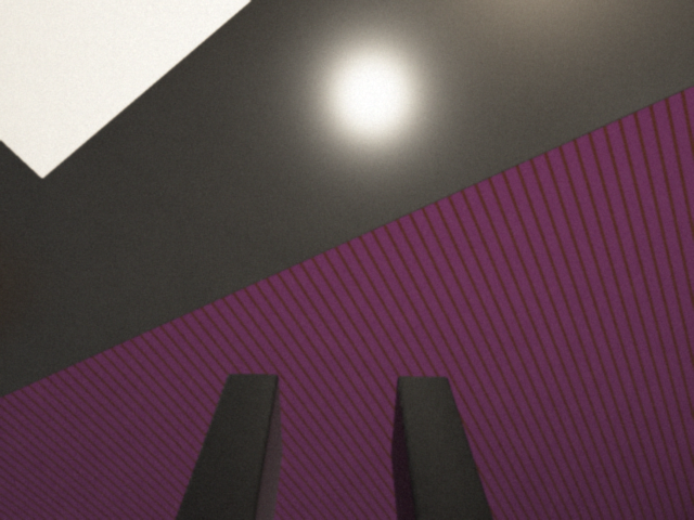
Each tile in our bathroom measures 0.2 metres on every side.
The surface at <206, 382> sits 1.56 metres from the camera.
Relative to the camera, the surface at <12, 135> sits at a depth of 0.44 metres.
